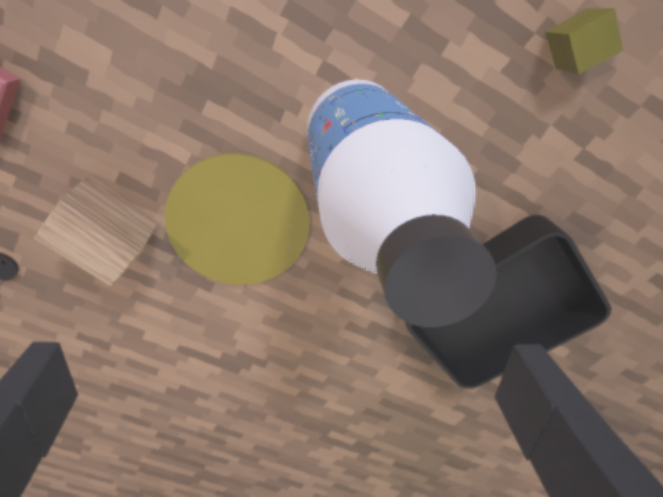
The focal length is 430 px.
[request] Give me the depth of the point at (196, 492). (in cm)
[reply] 43.5 cm
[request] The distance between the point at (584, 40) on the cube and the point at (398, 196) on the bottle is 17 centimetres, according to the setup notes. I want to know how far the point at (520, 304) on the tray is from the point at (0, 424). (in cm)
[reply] 33.4 cm
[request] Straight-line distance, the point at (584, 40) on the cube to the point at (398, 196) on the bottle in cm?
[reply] 17 cm
